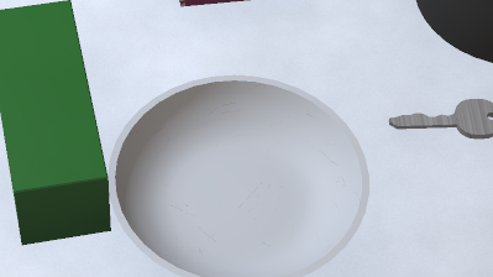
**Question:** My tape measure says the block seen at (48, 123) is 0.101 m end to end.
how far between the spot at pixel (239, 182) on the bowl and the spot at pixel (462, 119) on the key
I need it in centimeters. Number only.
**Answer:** 10.4

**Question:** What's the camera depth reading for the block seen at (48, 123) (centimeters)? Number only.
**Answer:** 57.8

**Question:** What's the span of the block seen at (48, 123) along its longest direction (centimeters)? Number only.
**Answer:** 10.1

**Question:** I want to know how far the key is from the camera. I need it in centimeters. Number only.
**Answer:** 62.8

